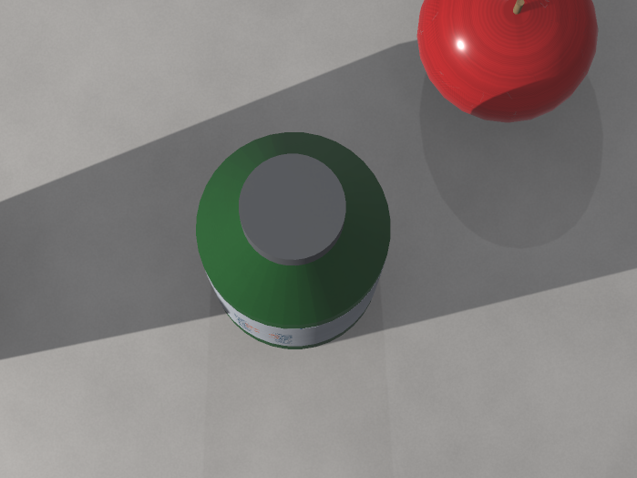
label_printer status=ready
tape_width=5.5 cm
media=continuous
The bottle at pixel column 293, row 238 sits 49 cm from the camera.
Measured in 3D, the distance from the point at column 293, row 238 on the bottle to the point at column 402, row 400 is 14 cm.
